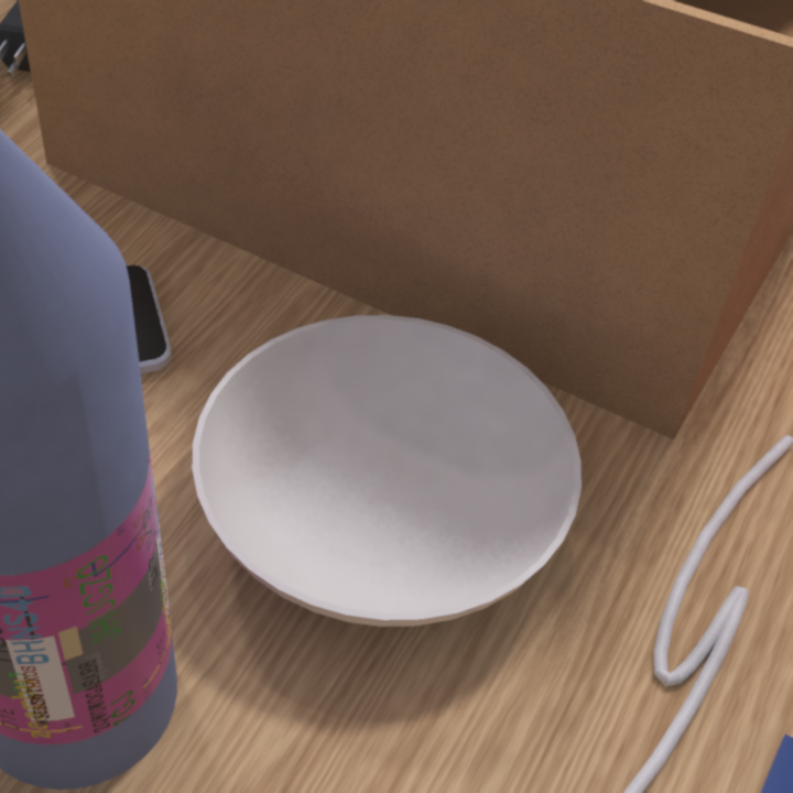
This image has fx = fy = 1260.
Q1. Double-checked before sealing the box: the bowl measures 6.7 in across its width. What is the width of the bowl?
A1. 6.7 in

